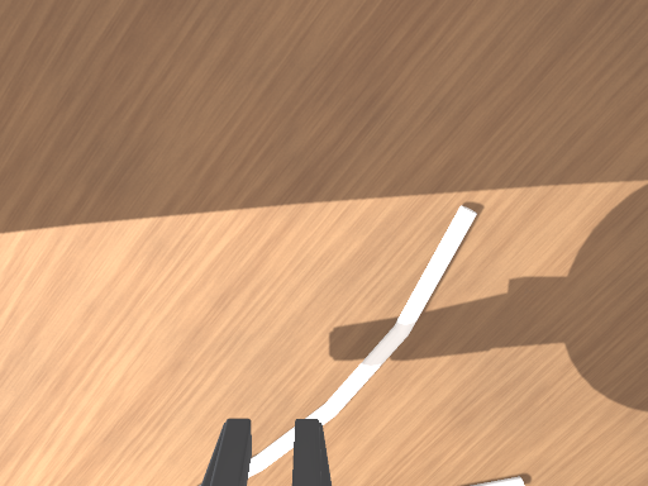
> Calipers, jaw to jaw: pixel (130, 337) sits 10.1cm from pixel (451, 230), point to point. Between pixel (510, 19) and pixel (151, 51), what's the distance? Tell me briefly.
Straight line: 9.2cm.
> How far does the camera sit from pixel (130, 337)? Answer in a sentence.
The camera is 15.5cm from pixel (130, 337).
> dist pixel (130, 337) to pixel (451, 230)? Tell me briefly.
10.1cm
